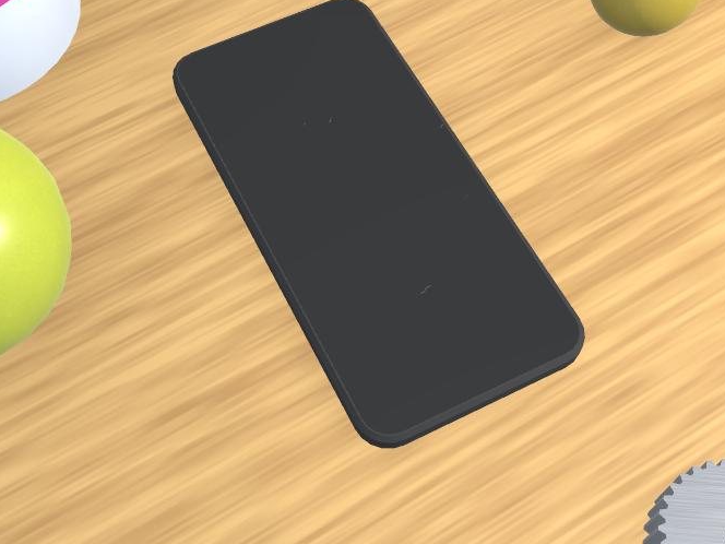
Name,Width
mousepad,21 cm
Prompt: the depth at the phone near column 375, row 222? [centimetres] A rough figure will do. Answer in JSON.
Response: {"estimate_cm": 34}

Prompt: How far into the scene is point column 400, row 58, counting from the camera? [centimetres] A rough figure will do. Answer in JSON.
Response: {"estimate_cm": 37}

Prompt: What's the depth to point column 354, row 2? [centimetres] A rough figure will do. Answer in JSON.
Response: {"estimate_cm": 38}

